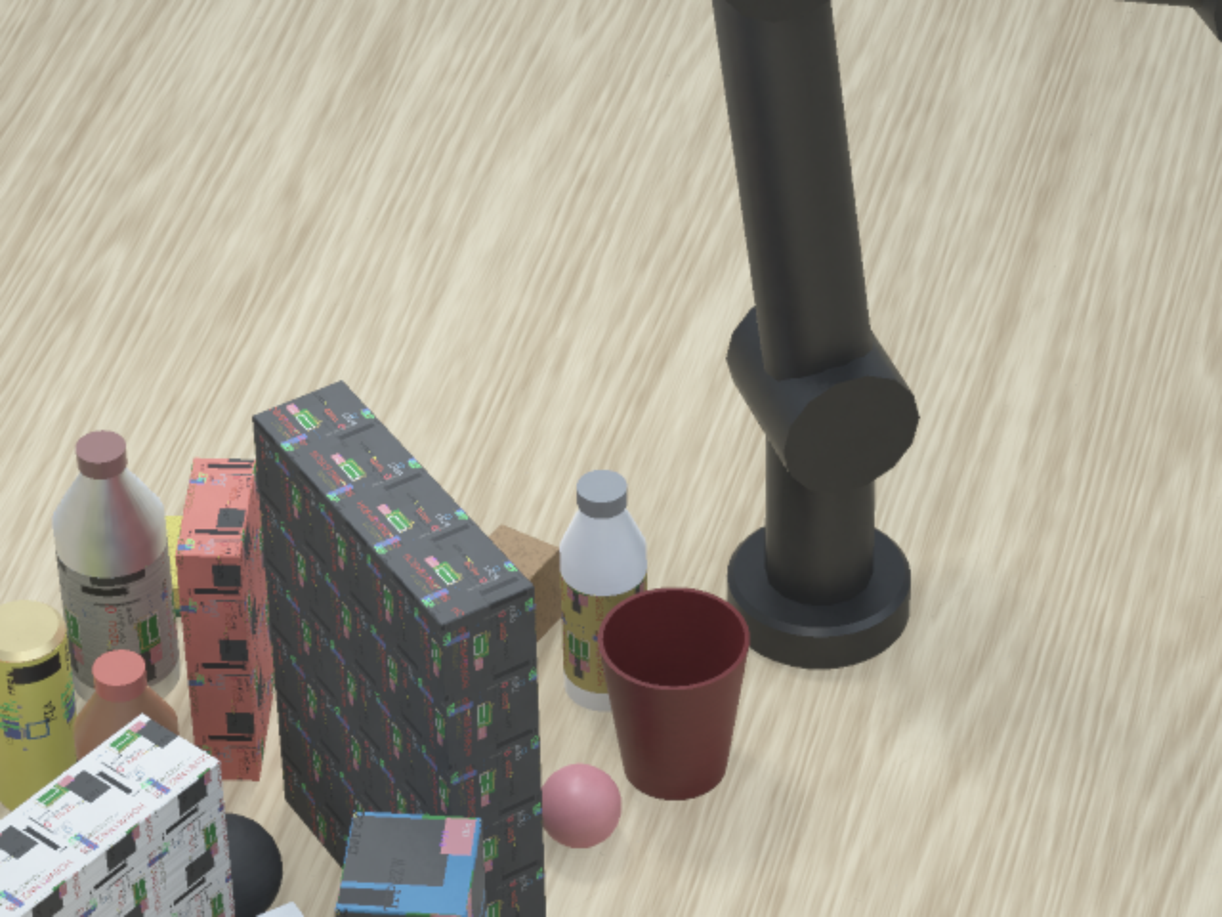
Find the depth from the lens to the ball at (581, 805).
275 cm

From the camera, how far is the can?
274 cm

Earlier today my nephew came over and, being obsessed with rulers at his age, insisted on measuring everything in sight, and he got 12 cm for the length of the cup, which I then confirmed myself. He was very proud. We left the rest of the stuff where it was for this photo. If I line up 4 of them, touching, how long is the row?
48 cm

